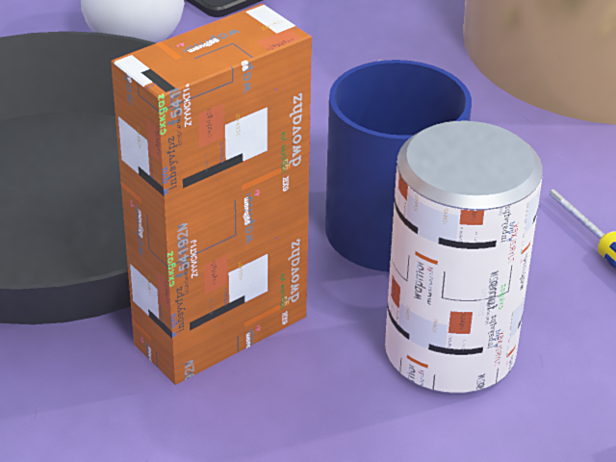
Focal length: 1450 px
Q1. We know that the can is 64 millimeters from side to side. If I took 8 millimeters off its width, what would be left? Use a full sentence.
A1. That comes to 56 millimeters.

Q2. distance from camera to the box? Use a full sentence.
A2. Relative to the camera, the box sits at a depth of 658 millimeters.

